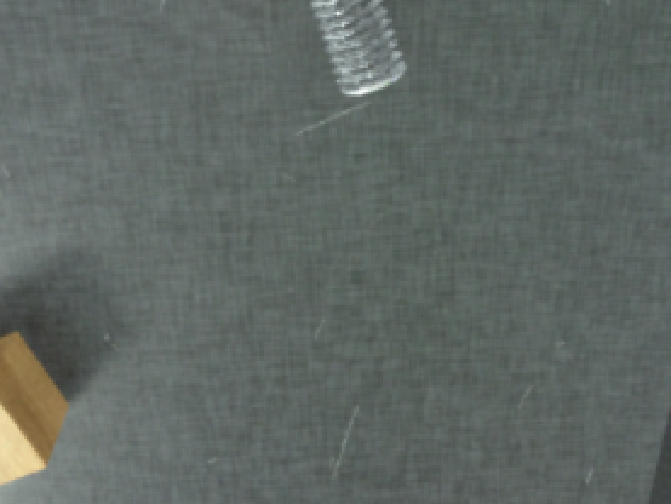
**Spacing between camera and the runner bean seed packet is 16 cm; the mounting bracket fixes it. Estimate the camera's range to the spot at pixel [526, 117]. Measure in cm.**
Approx. 31.1 cm.

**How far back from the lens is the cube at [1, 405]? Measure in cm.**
Approx. 31.4 cm.

